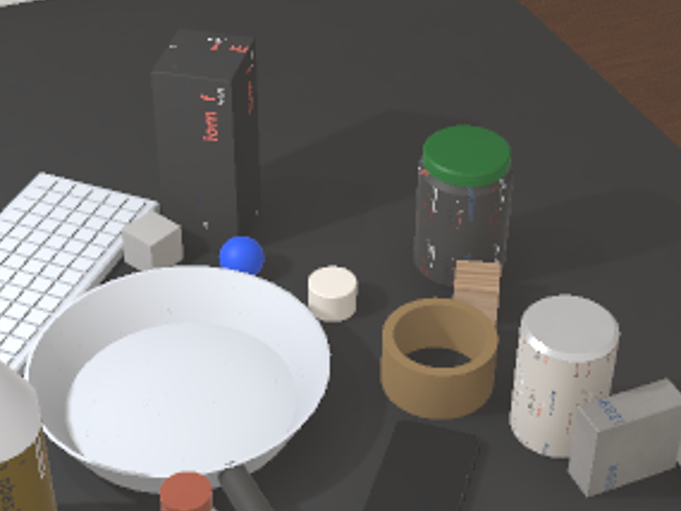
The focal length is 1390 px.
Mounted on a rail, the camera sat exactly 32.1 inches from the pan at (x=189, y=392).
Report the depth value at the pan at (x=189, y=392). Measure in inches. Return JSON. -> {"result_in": 32.1}
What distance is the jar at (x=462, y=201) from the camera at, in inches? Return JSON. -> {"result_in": 33.3}
